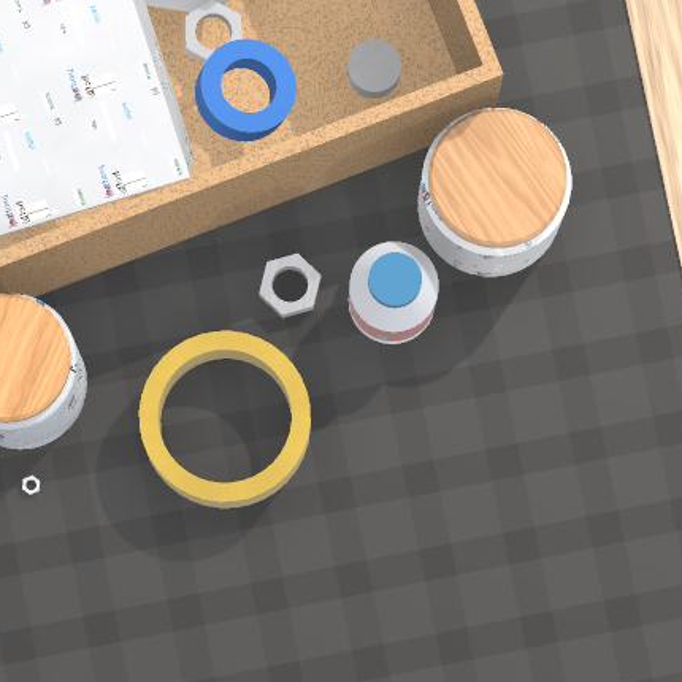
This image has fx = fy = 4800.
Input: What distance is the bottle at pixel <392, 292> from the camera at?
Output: 2.67 m
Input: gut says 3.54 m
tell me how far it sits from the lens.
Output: 2.67 m
